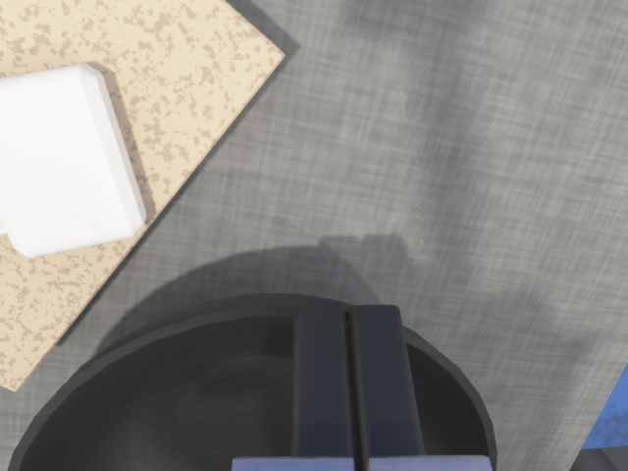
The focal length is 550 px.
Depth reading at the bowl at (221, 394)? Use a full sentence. Along the camera's viewing axis, the bowl at (221, 394) is 21.2 cm out.
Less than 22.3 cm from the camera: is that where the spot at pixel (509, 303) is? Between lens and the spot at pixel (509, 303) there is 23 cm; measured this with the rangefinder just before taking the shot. No.
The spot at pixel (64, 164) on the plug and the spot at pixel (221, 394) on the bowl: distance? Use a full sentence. The vector from the spot at pixel (64, 164) on the plug to the spot at pixel (221, 394) on the bowl has a length of 12.1 cm.
